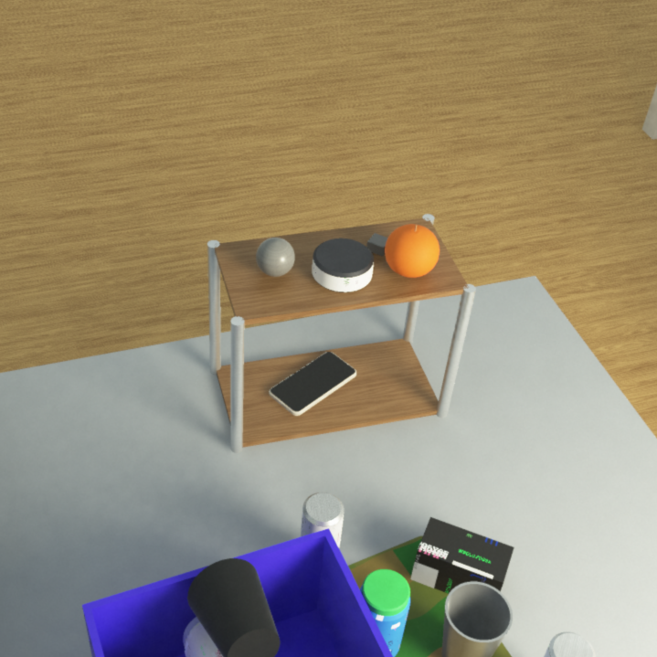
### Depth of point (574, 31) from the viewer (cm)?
407.8 centimetres

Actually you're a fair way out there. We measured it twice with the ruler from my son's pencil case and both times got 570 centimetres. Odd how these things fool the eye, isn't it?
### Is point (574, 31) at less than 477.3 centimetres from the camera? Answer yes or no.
no

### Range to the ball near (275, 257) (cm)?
185.4 centimetres

